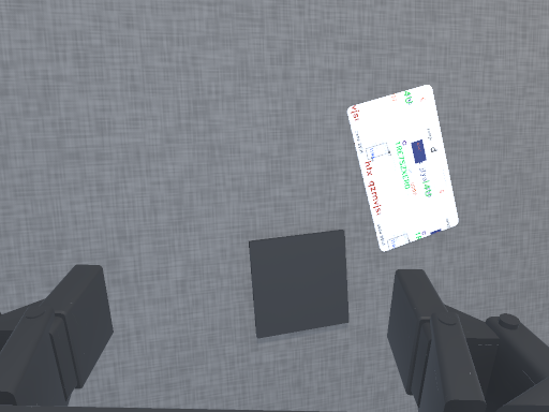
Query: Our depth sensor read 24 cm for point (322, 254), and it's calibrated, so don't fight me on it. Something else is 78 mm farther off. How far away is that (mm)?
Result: 318
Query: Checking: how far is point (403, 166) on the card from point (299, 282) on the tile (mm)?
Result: 90
